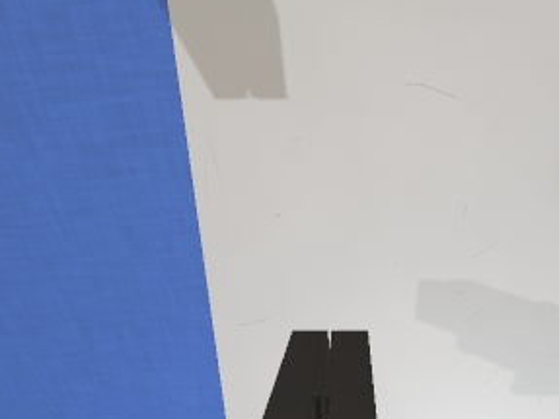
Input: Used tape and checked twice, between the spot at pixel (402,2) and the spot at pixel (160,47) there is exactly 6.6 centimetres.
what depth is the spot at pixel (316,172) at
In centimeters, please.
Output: ~12.4 cm.
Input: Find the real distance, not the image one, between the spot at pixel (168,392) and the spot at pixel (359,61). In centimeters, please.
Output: ~14.7 cm.
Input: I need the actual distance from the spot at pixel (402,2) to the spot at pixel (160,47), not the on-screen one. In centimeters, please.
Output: 6.6 cm.
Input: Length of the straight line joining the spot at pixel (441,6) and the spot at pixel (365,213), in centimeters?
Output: ~5.9 cm.
